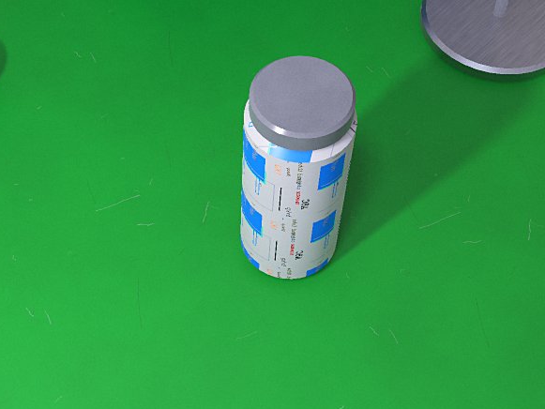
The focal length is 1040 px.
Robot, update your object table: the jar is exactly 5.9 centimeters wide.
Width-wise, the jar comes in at 5.9 centimeters.
